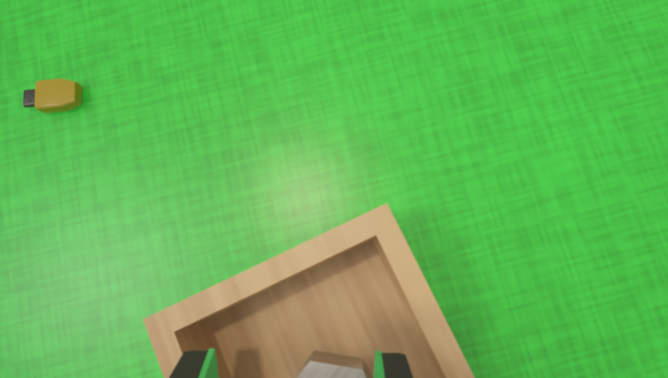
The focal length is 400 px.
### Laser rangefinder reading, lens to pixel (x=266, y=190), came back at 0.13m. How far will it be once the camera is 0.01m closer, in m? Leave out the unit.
0.12

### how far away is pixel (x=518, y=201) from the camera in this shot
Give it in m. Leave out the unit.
0.126

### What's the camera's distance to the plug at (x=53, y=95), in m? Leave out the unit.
0.133

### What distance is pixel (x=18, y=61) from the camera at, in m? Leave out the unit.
0.142

